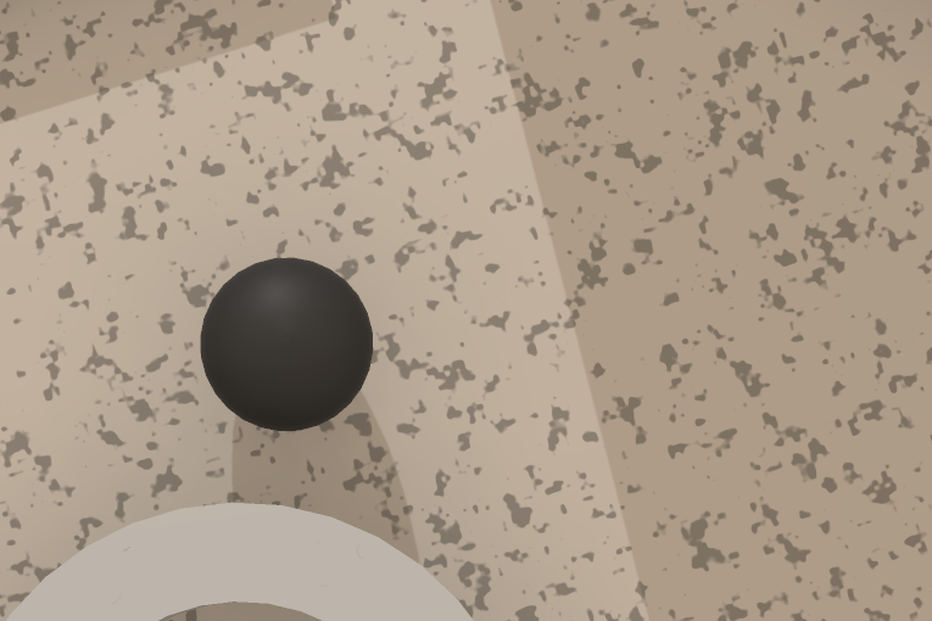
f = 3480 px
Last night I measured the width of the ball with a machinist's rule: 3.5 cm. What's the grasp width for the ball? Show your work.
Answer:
Actual span ≈ 3.5 cm (from the question)
No estimate is needed, so the answer is 3.5 cm.
